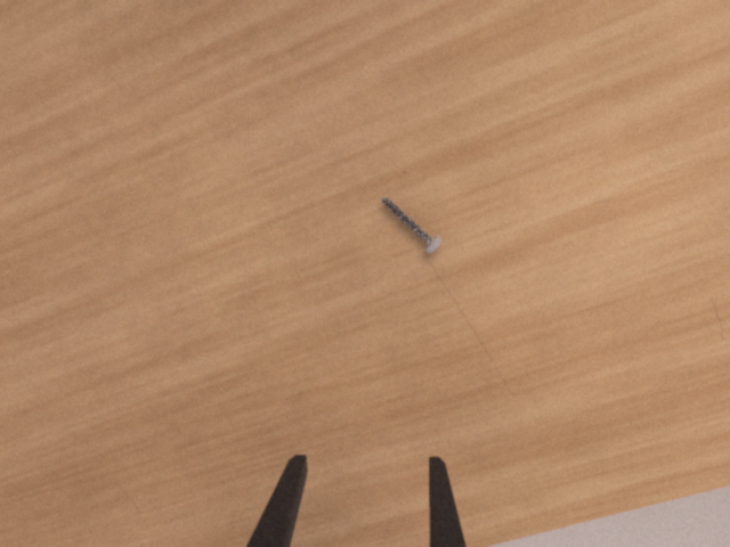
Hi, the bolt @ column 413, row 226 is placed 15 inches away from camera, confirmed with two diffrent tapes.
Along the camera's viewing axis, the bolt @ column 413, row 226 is 15 inches out.
